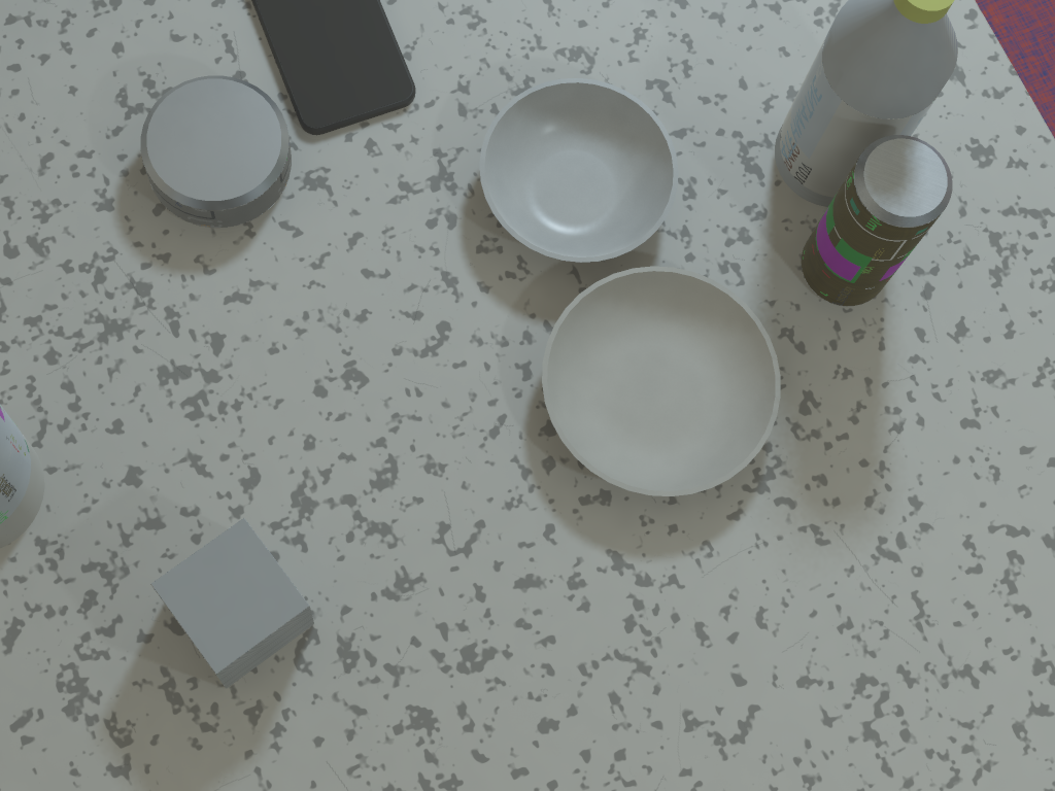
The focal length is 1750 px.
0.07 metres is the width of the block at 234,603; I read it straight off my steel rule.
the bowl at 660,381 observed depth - 1.23 metres
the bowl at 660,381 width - 0.16 metres
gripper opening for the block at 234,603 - 0.07 metres
